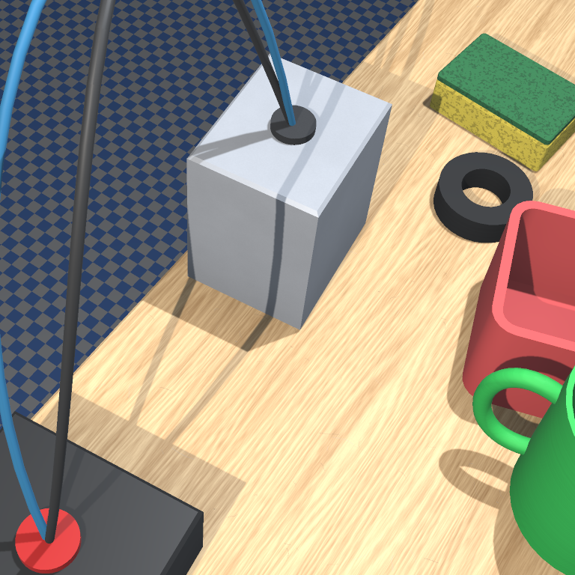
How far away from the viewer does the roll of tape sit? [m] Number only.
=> 0.678
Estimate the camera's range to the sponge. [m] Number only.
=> 0.688
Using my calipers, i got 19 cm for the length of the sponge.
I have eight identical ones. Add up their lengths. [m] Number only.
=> 1.52
